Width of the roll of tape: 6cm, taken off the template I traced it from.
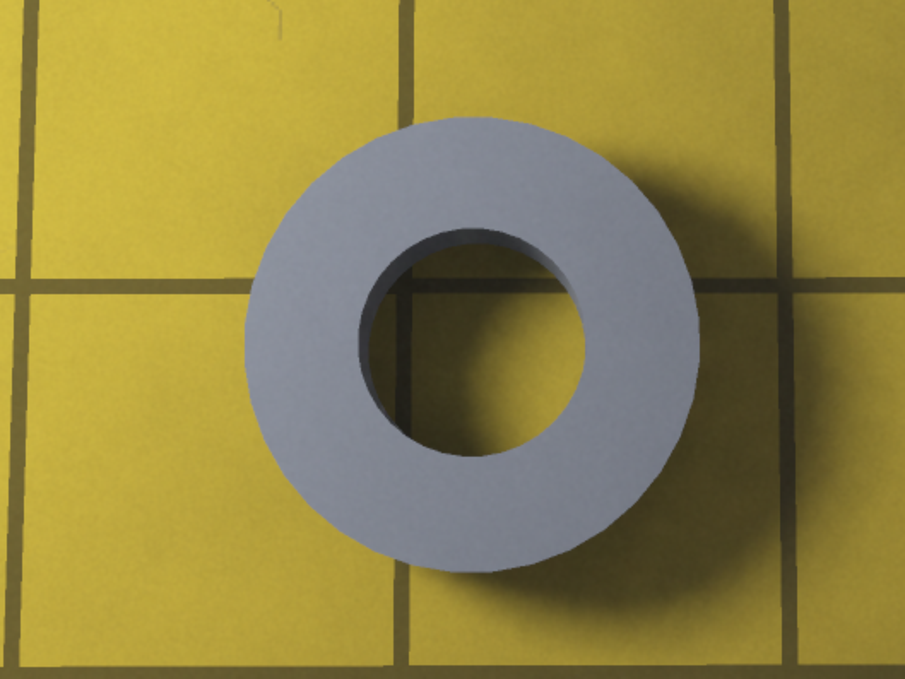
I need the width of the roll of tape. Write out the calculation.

Physical span = 6.0 cm (given)
No estimate is needed, so the answer is 6.0 cm.
